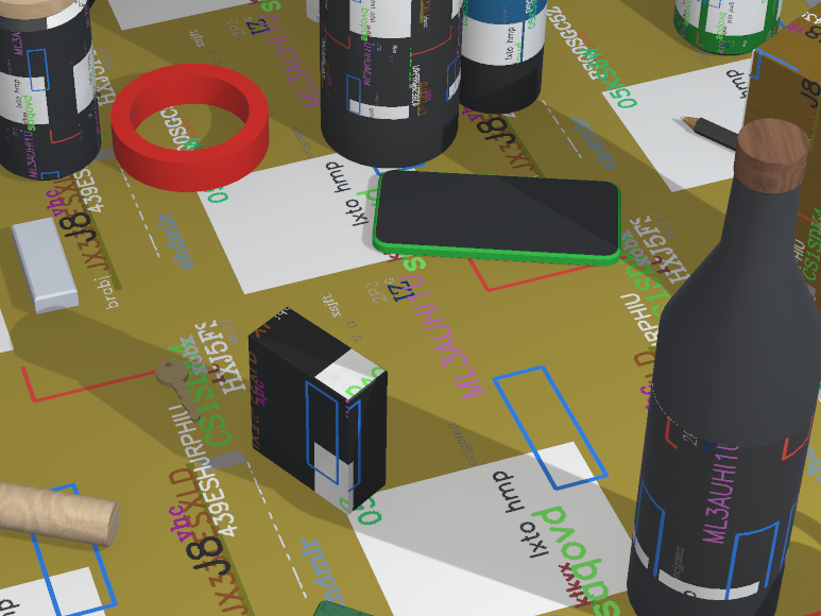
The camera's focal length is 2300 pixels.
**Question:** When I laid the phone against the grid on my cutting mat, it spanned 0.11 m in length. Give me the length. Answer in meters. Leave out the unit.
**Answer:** 0.11

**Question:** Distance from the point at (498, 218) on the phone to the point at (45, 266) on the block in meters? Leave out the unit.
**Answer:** 0.21

